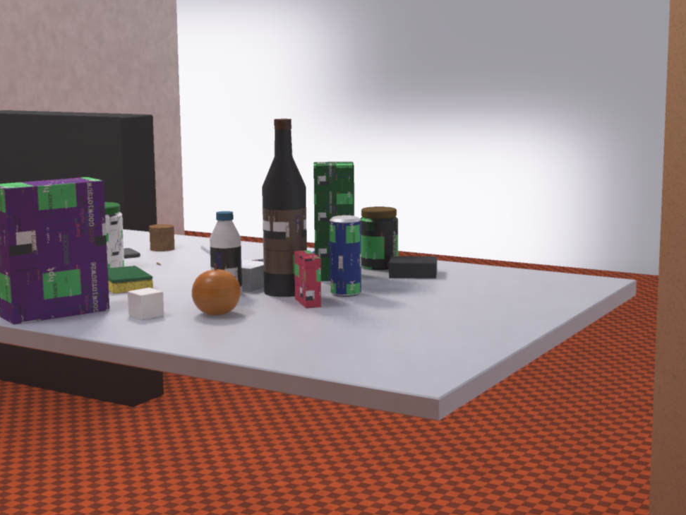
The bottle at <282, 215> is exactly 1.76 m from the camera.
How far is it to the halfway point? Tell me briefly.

That would be 0.88 m.

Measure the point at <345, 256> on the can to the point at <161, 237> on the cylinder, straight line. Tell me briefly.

Straight line: 0.55 m.

